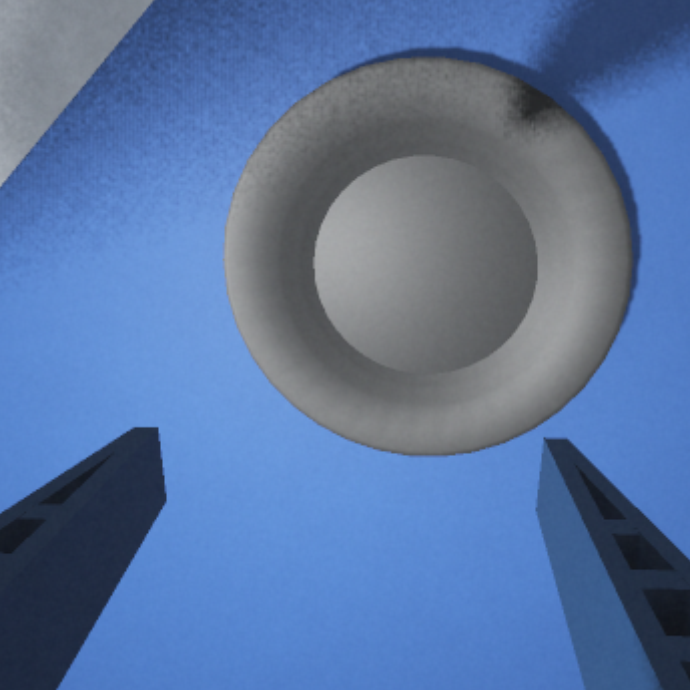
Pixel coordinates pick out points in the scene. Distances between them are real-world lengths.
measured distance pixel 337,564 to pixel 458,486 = 0.107 m
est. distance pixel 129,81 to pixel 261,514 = 0.284 m
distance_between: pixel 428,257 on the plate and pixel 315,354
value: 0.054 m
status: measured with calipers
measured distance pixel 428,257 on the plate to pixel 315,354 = 0.054 m
